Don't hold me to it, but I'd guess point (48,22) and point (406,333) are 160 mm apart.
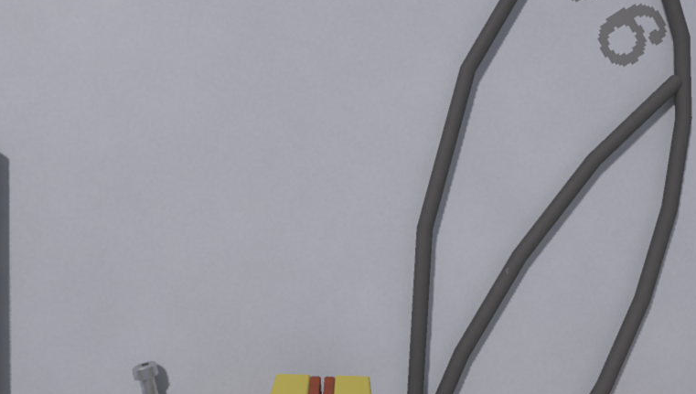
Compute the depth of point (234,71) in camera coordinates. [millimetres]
132mm
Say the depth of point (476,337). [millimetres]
136mm
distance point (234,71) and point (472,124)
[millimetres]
50mm
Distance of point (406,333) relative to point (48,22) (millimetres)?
94mm
